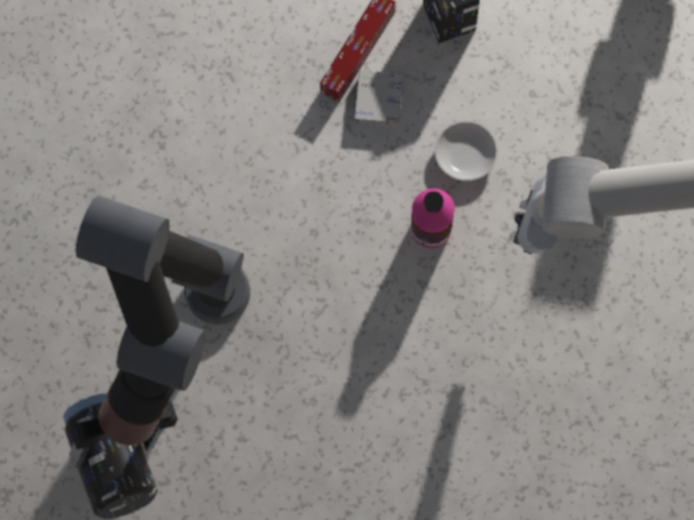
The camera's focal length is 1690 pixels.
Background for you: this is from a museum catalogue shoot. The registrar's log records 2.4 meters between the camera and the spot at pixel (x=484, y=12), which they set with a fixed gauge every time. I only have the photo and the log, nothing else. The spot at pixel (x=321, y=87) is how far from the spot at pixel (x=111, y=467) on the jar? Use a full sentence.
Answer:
The 3D distance between the spot at pixel (x=111, y=467) on the jar and the spot at pixel (x=321, y=87) comes to 0.68 meters.
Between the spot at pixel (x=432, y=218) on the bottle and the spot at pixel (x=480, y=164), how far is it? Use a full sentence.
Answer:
The segment joining the spot at pixel (x=432, y=218) on the bottle and the spot at pixel (x=480, y=164) has a length of 0.17 meters.
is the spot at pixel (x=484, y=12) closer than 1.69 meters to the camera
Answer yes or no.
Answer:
No.
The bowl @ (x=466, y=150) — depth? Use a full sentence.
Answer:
The z-distance from the camera to the bowl @ (x=466, y=150) is 2.34 meters.
